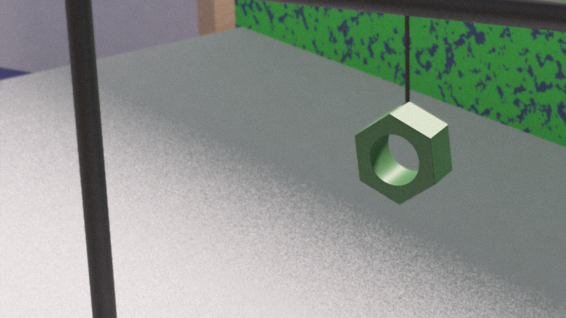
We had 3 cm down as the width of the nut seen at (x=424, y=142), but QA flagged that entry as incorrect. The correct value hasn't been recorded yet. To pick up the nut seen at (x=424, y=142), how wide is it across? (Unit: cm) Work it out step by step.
Distance from the camera ≈ 73.6 cm
Opposite edges: (359, 180), (447, 126)
Span in the image = √((447 - 359)² + (180 - 126)²) = 103 px
Focal length ≈ 1600 px
Real span = distance from the camera · span in the image / focal length = 73.6 · 103 / 1600 = 4.7 cm
